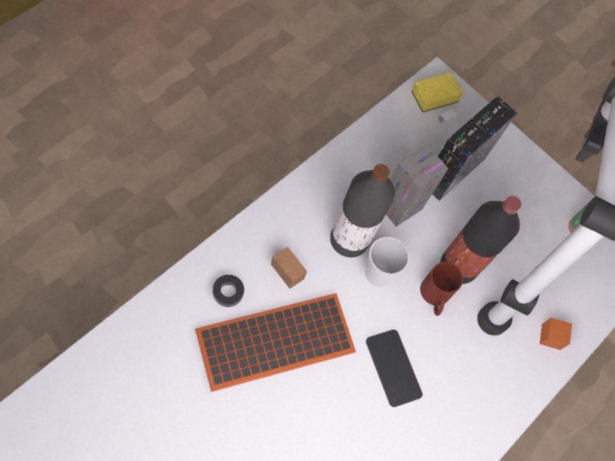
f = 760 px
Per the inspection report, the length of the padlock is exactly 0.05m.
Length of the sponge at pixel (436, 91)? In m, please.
Maybe 0.11m.
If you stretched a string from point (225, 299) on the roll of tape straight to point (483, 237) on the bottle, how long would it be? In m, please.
Estimated: 0.53m.
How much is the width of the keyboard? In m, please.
0.13m or so.
